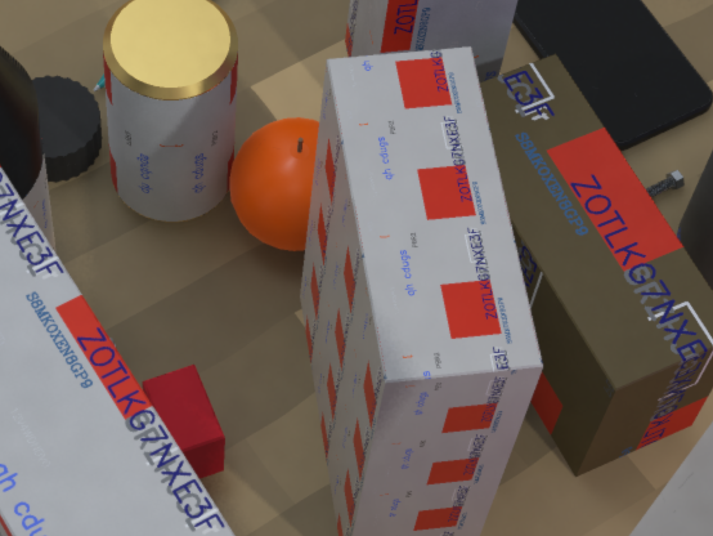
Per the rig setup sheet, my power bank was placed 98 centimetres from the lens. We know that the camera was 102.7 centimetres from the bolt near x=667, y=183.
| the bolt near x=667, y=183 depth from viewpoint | 102.7 centimetres |
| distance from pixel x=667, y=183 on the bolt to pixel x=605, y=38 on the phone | 9.9 centimetres |
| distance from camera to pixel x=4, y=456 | 59.9 centimetres |
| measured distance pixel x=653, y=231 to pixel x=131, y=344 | 27 centimetres |
